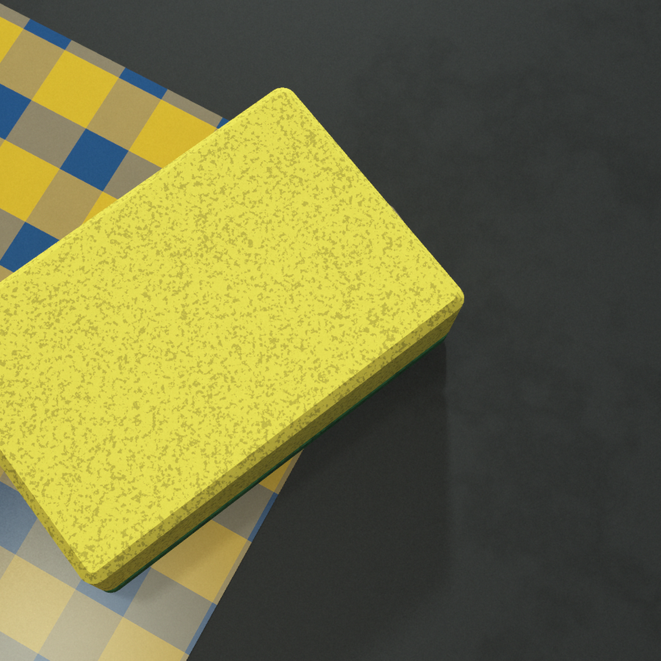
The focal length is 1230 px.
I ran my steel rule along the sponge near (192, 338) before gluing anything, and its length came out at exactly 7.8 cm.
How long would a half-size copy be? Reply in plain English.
It works out to 3.9 cm.
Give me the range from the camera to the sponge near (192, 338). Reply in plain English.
In camera coordinates, the sponge near (192, 338) has a depth of 20.4 cm.
